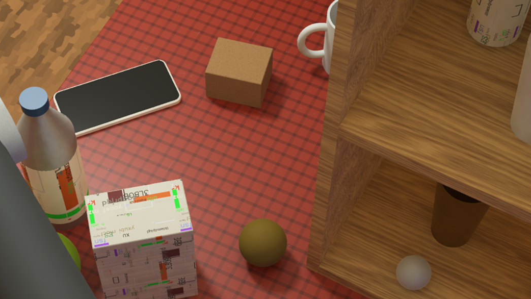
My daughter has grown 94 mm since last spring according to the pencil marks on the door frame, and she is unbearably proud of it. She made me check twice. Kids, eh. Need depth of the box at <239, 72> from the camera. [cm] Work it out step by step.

Physical size: about 8.2 cm
Edge pixels: (207, 65), (269, 79)
Size in pixels = sqrt((269 - 207)^2 + (79 - 65)^2) = 64 px
Focal length: about 1020 px
Depth = focal length * physical size / size in pixels = 1020 * 8.2 / 64 = 130.7 cm
